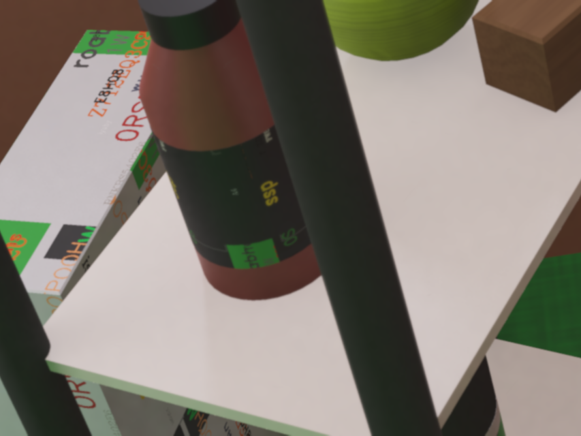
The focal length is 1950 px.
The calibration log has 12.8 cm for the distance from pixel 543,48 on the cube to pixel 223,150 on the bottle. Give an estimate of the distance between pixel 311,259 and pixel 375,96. 9.6 cm
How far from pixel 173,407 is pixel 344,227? 34.7 cm
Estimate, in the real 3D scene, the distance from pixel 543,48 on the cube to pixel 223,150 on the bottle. 12.8 cm
